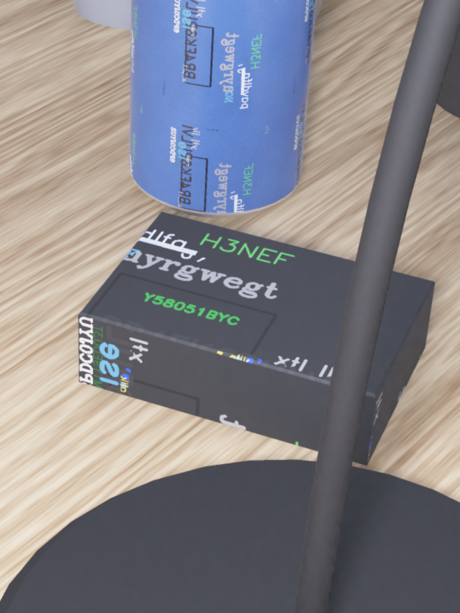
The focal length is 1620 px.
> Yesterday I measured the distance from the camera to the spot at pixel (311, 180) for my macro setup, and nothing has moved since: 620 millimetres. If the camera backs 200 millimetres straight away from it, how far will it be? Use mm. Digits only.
820
